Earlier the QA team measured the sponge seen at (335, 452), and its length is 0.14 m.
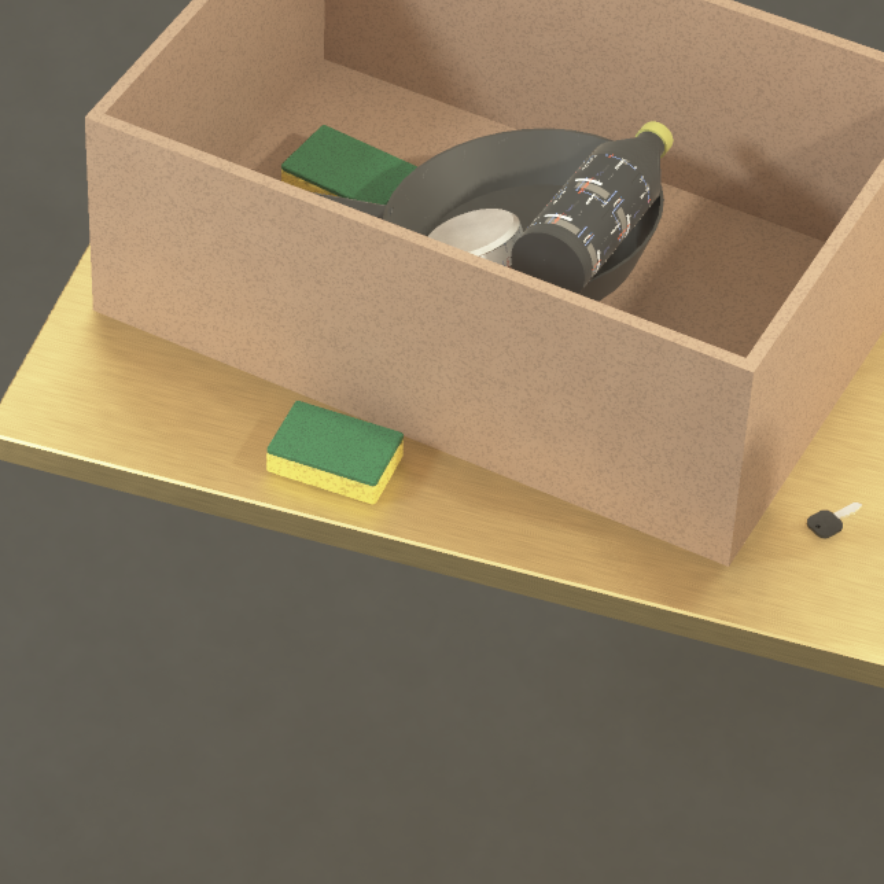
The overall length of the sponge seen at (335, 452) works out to 0.14 m.
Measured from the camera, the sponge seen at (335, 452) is 4.28 m away.
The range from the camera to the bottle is 4.28 m.
